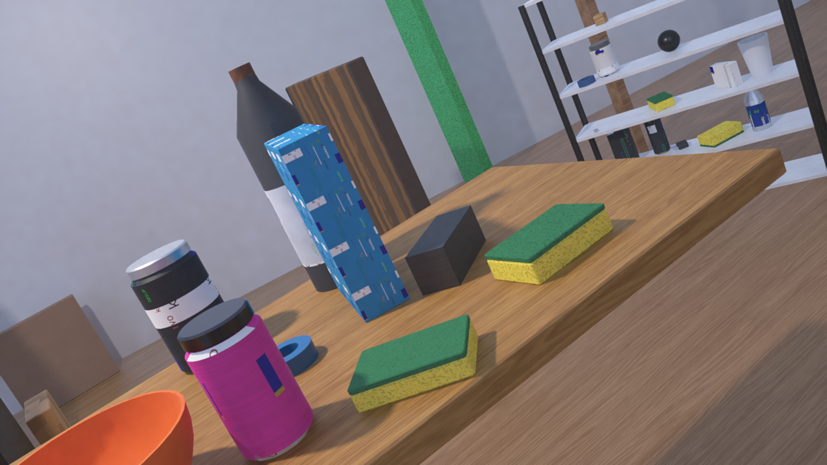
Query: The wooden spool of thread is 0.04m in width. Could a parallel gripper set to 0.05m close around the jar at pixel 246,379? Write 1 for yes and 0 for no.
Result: 0
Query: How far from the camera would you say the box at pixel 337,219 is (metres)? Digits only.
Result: 0.79
